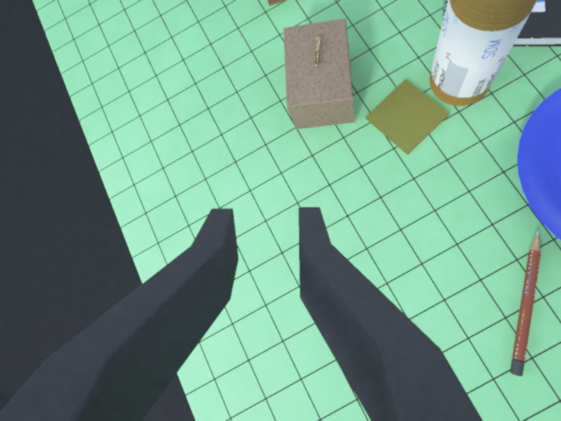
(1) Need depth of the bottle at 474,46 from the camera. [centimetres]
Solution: 25.2 centimeters.
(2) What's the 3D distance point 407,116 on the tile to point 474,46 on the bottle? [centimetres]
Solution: 8.7 centimeters.
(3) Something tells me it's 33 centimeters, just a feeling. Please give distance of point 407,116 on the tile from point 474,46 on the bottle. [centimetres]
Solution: 8.7 centimeters.
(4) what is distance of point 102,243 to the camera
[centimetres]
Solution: 147.2 centimeters.
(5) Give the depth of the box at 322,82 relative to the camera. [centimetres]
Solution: 31.4 centimeters.
